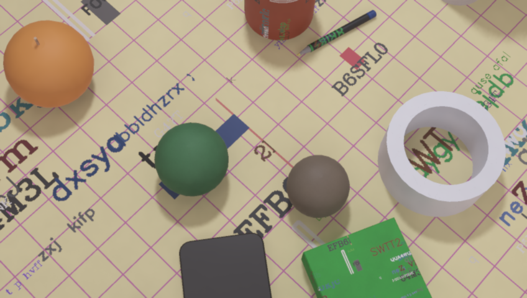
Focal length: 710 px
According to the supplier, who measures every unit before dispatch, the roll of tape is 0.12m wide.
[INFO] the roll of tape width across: 0.12m
